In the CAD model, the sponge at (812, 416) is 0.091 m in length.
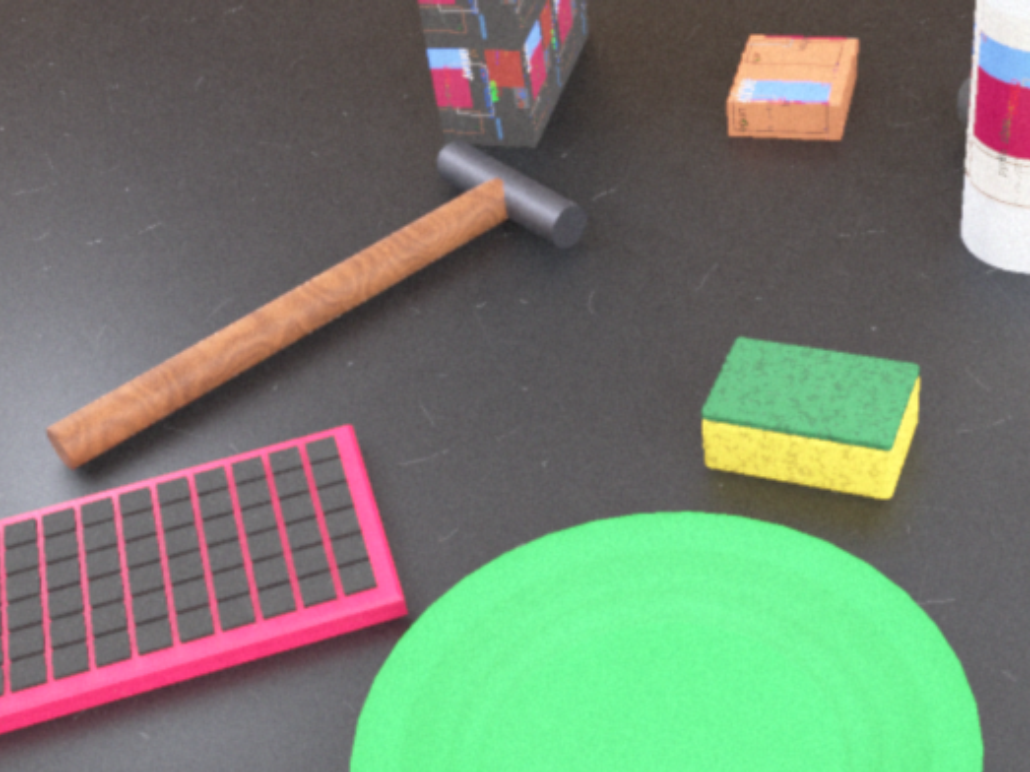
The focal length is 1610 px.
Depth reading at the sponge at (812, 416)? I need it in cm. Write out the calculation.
True size ≈ 9.1 cm, as given
Edge pixels: (707, 399), (910, 432)
Size in the image = √((910 − 707)² + (432 − 399)²) = 206 px
Depth = focal length × true size / size in the image = 1610 × 9.1 / 206 = 71.1 cm
